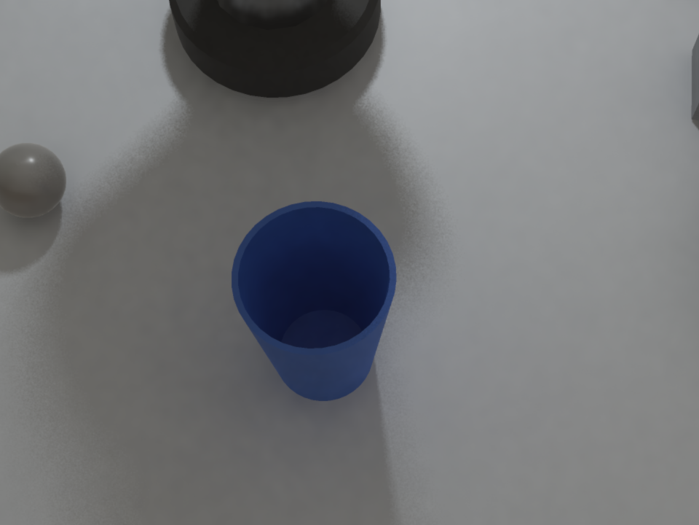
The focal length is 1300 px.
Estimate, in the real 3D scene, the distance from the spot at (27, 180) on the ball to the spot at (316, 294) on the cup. 0.16 meters
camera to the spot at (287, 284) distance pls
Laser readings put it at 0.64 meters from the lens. 0.64 meters
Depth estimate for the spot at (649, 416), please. 0.66 meters
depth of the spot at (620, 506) 0.64 meters
